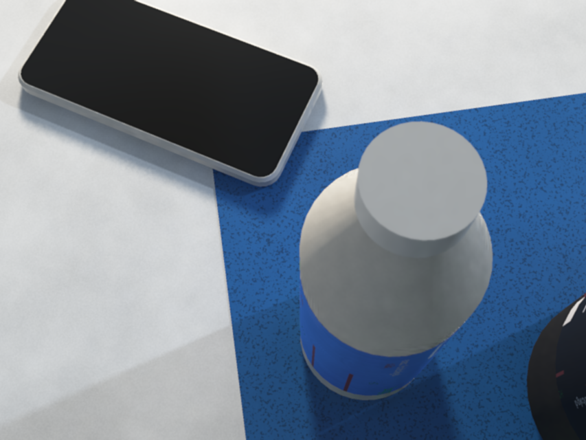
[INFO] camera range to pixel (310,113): 377 mm.
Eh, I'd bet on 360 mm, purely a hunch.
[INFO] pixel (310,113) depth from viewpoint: 377 mm.
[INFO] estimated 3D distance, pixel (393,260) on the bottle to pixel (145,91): 218 mm.
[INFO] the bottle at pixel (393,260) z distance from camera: 191 mm.
